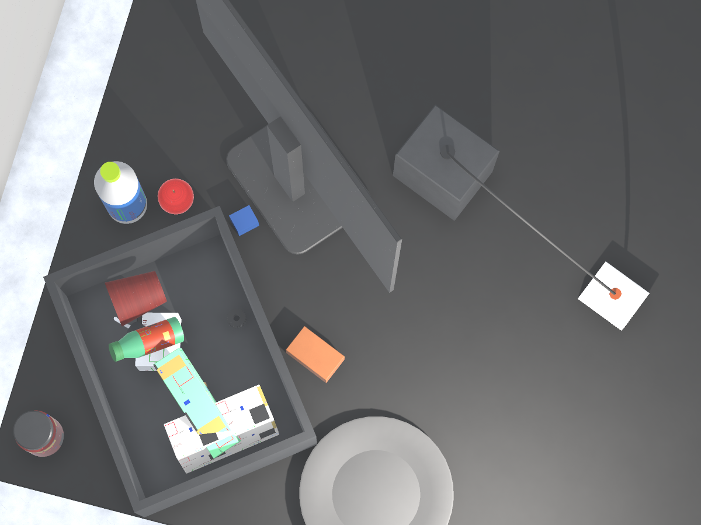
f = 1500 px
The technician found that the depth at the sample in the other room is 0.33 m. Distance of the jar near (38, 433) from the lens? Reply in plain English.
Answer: The z-distance from the camera to the jar near (38, 433) is 2.33 m.
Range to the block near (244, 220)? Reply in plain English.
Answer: Measured from the camera, the block near (244, 220) is 2.48 m away.
